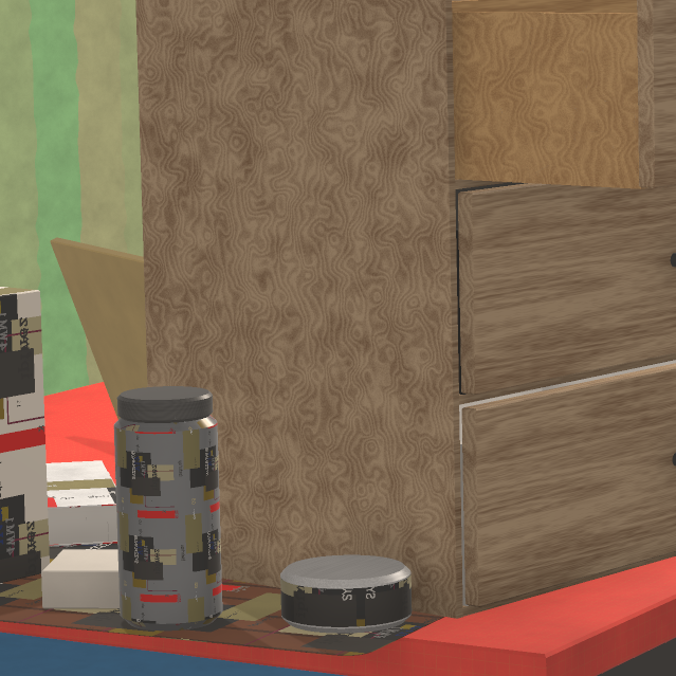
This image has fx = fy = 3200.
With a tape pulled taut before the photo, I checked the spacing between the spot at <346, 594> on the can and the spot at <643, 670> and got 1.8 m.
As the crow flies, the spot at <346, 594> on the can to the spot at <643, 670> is 1.8 m.
